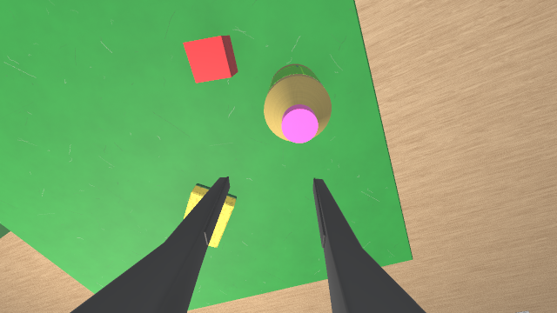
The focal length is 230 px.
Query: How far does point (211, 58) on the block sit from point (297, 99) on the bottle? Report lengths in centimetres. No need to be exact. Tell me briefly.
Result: approx 12 centimetres
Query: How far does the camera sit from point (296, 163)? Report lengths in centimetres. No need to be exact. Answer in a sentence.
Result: Its depth is about 36 centimetres.
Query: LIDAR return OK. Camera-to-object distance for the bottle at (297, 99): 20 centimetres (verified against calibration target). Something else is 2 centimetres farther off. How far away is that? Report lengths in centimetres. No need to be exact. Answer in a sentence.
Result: That comes to 22 centimetres.
